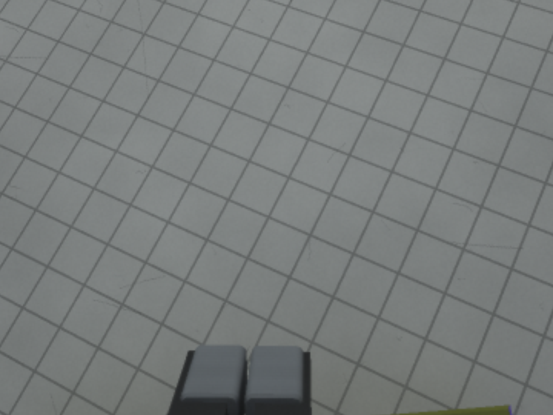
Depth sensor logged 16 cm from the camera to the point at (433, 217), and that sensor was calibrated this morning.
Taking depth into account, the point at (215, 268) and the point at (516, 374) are 7.9 cm apart.
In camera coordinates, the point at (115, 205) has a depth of 17.6 cm.
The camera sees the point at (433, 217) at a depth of 16 cm.
